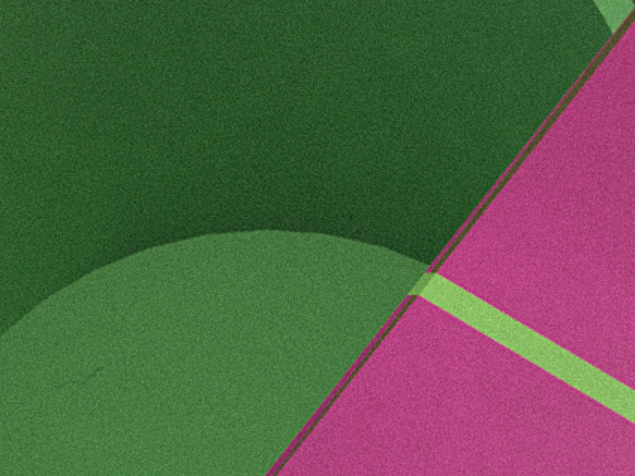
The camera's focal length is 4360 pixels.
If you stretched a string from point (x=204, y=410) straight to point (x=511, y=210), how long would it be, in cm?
21.2 cm
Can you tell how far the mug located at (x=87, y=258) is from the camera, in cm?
45.7 cm
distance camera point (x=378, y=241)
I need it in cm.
45.9 cm
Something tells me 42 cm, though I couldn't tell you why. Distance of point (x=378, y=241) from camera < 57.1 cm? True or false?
True
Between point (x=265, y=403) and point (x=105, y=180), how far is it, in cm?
2.9 cm
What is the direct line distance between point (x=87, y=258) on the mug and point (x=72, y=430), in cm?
1.9 cm
